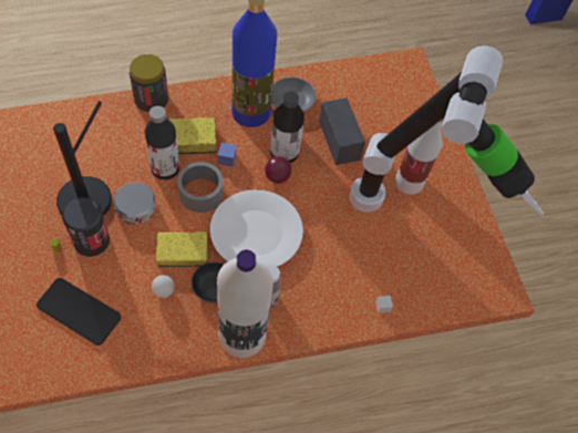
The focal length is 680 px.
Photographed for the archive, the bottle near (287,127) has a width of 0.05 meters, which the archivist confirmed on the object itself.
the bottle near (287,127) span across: 0.05 meters
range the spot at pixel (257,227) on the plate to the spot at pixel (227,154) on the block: 0.15 meters
